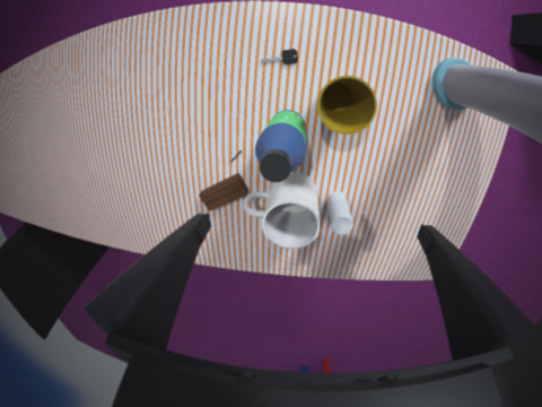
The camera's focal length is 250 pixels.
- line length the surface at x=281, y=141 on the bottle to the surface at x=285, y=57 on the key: 17.2 centimeters
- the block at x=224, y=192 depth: 43.5 centimeters
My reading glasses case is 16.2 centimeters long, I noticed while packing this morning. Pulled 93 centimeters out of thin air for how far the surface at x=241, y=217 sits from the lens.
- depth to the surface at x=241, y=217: 48.2 centimeters
